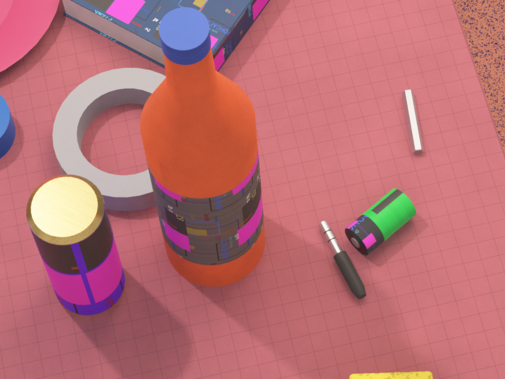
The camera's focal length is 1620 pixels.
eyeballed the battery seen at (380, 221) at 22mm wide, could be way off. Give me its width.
26mm.
